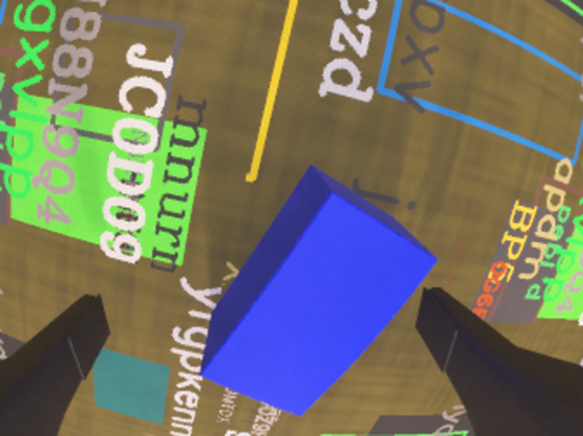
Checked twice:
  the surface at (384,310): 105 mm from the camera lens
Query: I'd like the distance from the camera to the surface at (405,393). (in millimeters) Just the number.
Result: 171
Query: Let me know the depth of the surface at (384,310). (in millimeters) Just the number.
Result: 105
